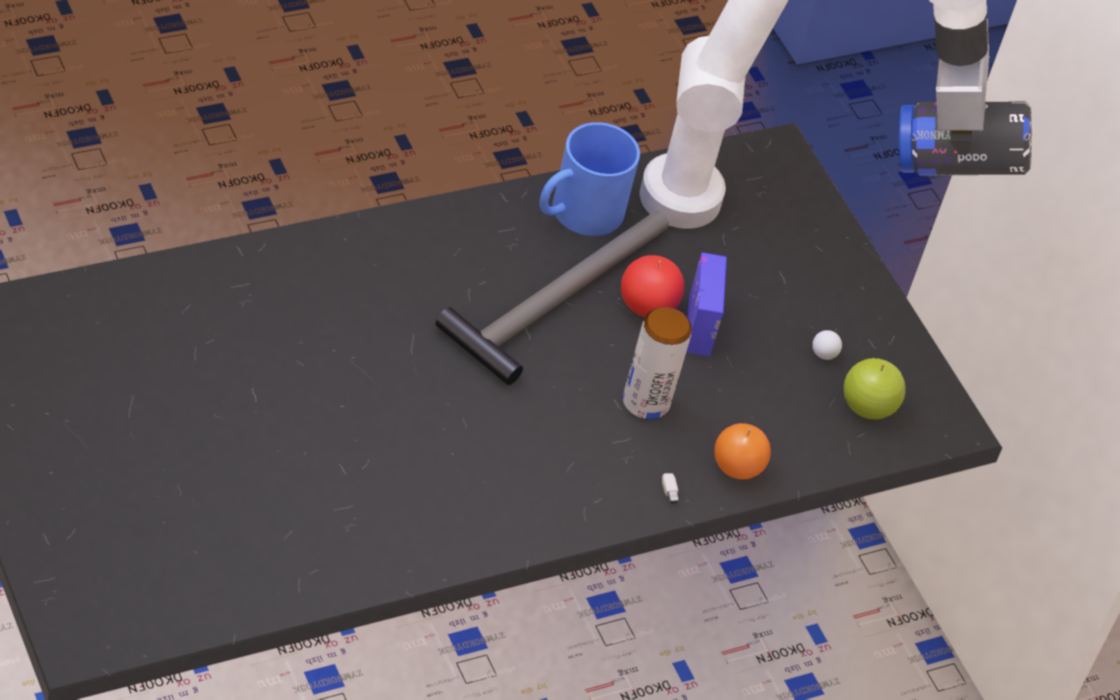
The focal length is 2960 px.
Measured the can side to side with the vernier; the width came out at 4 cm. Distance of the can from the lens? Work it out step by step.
Physical span = 4.0 cm (given)
Opposite edges: (634, 356), (680, 369)
Span in pixels = √((680 − 634)² + (369 − 356)²) = 48 px
Distance = focal length × physical span / span in pixels = 2960 × 4.0 / 48 = 246.7 cm
